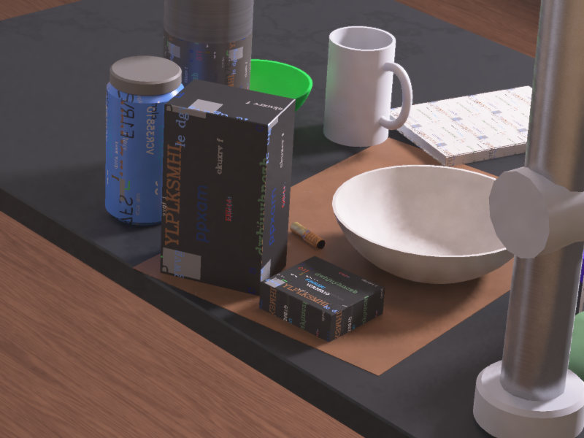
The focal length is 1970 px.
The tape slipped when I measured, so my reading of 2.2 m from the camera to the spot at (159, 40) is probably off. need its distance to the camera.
The distance between the lens and the spot at (159, 40) is 2.34 m.
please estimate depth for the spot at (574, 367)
Along the camera's viewing axis, the spot at (574, 367) is 1.66 m out.
